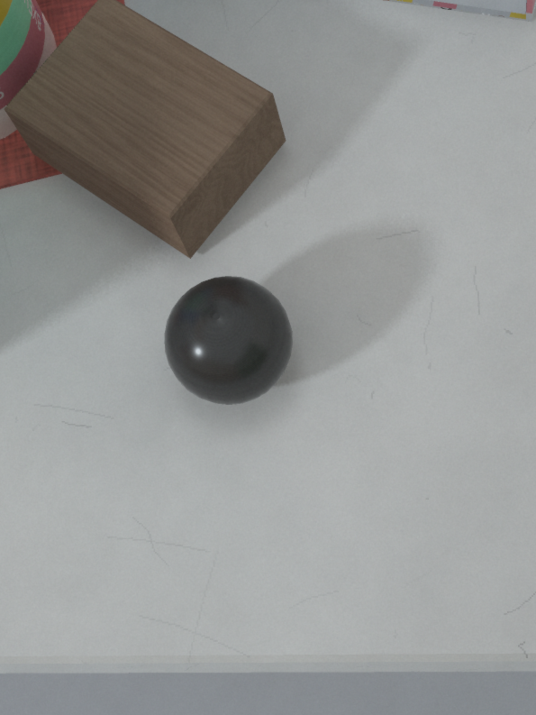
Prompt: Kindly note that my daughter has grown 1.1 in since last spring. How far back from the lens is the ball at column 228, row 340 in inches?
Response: 15.3 in

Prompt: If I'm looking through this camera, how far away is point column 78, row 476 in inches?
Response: 16.6 in

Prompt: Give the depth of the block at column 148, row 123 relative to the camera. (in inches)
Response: 16.6 in

